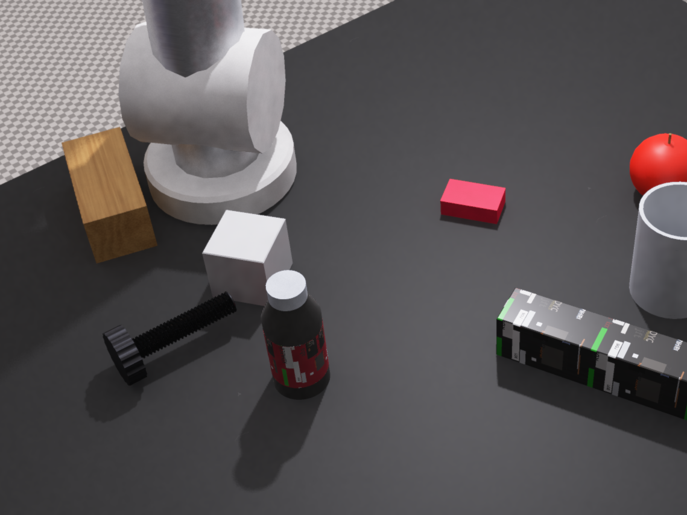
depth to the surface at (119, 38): 274.9 centimetres.
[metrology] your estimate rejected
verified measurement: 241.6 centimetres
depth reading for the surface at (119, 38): 241.6 centimetres.
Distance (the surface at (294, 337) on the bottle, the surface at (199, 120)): 21.4 centimetres.
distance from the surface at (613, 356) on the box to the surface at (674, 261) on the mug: 8.6 centimetres.
